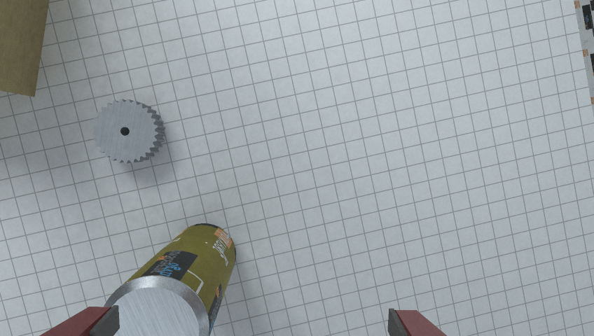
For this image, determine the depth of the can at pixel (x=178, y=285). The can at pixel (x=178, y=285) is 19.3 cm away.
19.3 cm
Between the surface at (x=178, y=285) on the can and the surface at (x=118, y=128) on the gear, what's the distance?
about 17 cm
